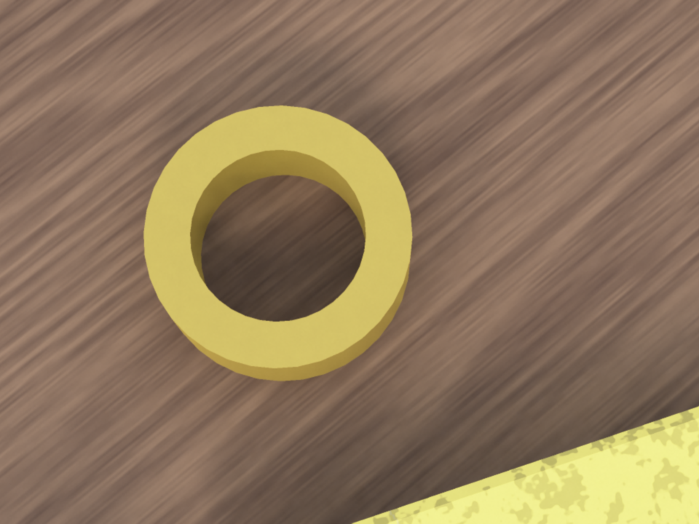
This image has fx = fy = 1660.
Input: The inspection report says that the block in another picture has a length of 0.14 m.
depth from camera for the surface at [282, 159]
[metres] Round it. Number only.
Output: 0.31
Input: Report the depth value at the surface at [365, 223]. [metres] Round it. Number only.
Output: 0.3
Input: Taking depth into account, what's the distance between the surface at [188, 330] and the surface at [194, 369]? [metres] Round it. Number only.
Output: 0.02
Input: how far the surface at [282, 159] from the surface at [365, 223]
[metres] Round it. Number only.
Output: 0.02
